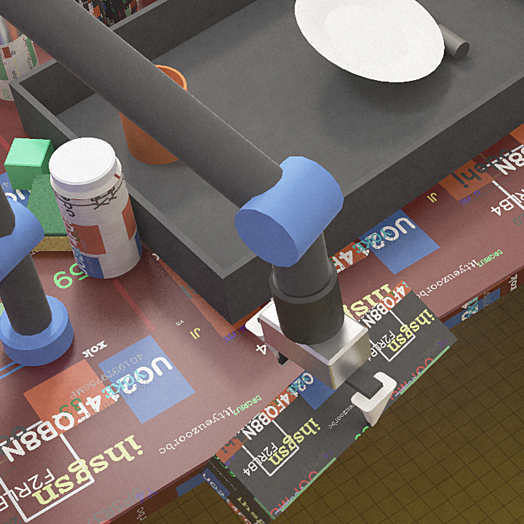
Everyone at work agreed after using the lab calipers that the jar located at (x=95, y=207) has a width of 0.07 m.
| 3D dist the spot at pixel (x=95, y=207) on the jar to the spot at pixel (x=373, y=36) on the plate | 0.44 m. |
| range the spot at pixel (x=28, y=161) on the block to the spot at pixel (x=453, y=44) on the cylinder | 0.53 m. |
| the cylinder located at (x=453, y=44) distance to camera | 1.66 m. |
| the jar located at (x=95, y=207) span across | 0.07 m. |
